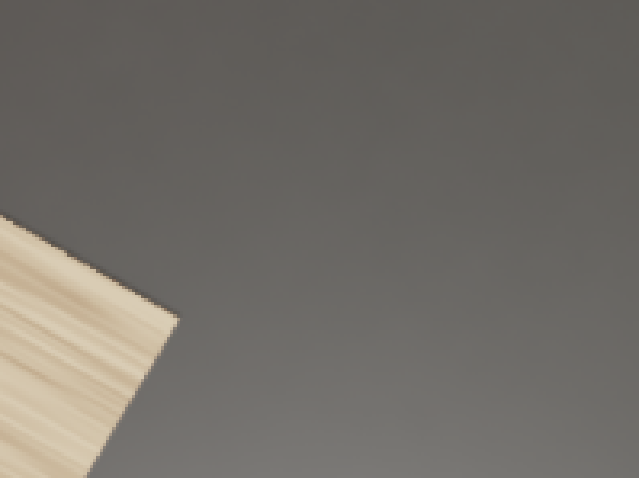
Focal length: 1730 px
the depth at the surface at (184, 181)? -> About 25.1 centimeters from the camera.
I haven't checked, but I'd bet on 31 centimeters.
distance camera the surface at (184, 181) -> It's 25.1 centimeters away.
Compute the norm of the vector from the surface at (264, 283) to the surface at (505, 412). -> My estimate is 4.1 centimeters.
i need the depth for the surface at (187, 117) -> Estimated at 24.9 centimeters.
